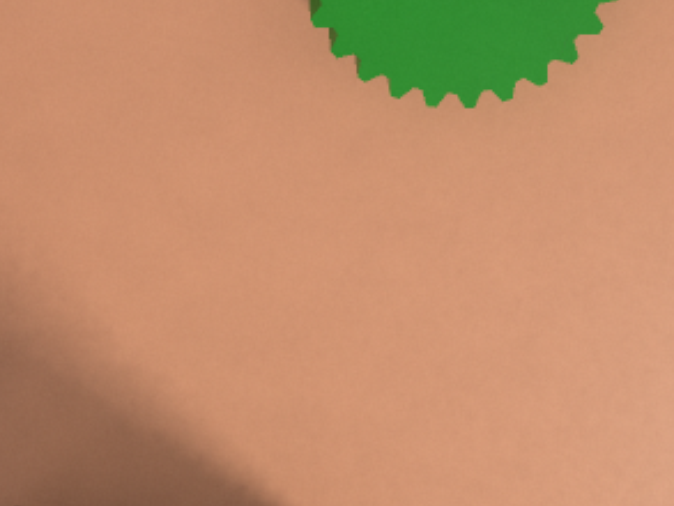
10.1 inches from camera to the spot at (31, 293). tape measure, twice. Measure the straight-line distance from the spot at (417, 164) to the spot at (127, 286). 2.4 inches
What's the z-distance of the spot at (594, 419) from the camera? 10.8 inches
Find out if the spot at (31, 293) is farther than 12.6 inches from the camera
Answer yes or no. no
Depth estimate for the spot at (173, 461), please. 10.8 inches
